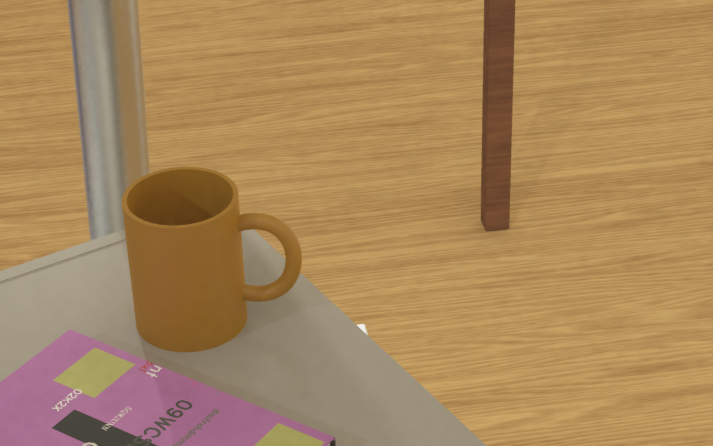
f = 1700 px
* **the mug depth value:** 99.4 centimeters
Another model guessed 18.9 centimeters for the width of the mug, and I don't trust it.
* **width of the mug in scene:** 10.2 centimeters
